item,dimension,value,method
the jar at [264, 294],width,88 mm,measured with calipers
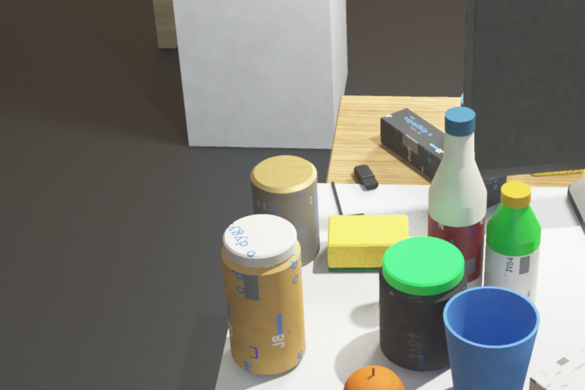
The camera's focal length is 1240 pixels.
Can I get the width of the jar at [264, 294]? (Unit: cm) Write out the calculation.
True span = 8.8 cm (your figure)
Answer: 8.8 cm
